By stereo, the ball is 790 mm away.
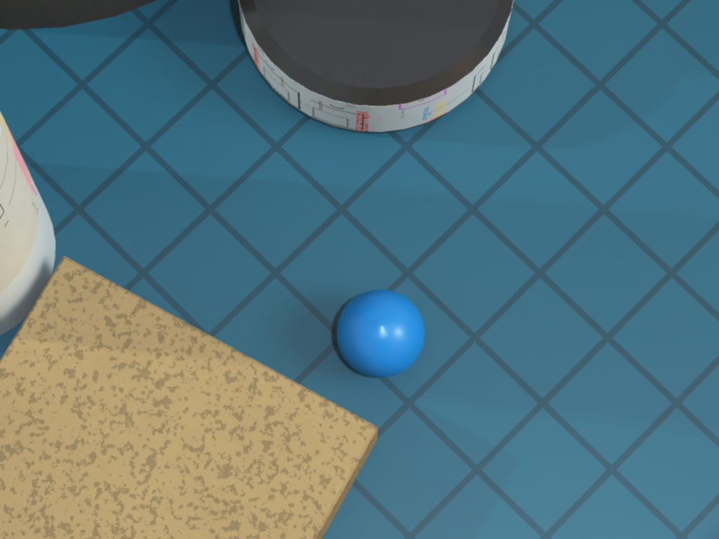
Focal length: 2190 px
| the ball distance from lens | 790 mm |
